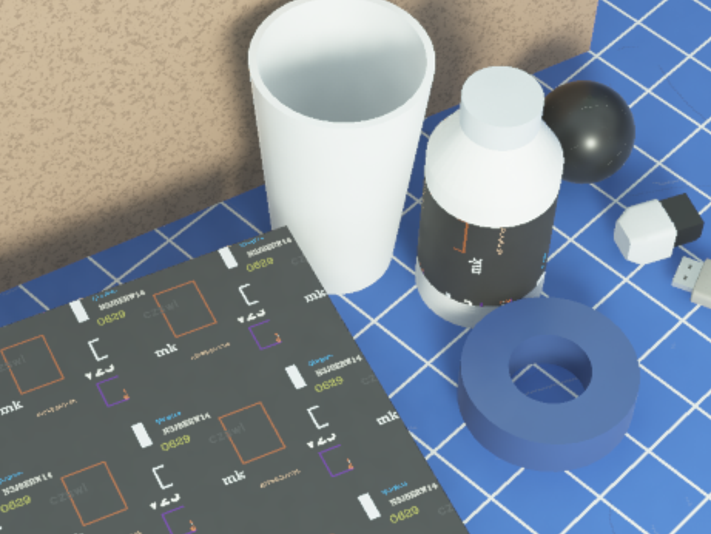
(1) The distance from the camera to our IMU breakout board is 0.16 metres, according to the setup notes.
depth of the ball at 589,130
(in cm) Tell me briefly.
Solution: It's roughly 87.8cm from the lens.
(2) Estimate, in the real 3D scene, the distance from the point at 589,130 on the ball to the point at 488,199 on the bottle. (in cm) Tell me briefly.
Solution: About 9.4cm, straight-line.
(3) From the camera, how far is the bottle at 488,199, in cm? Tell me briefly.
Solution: Roughly 80.2cm from the viewpoint.
